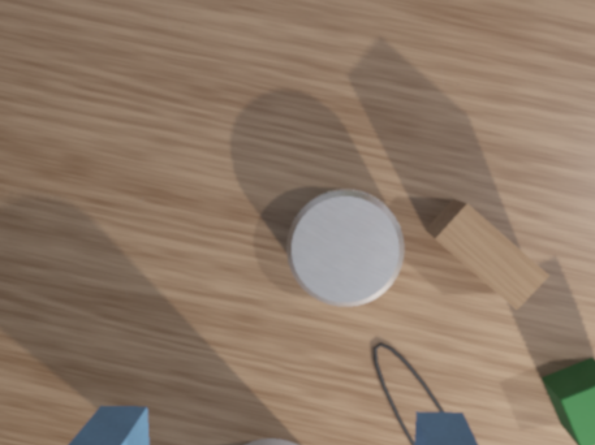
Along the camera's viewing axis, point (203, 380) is 45.5cm out.
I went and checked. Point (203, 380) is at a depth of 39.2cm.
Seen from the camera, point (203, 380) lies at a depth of 39.2cm.
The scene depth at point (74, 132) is 38.2cm.
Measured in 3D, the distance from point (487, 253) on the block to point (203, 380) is 21.2cm.
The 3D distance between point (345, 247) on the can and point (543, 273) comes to 11.7cm.
